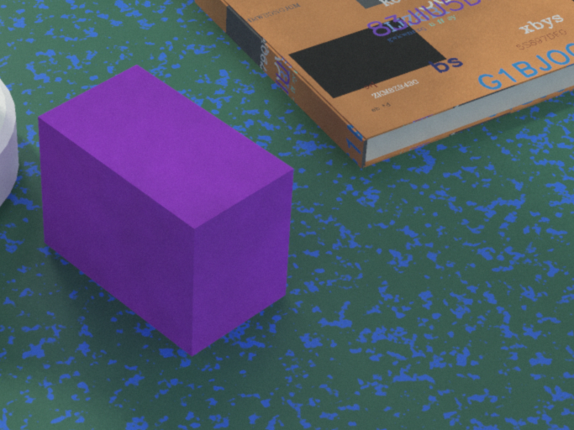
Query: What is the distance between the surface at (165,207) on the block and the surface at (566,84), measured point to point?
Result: 0.263m
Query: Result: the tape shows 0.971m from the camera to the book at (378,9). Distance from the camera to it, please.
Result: 0.971m
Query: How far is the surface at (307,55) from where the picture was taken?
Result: 0.937m
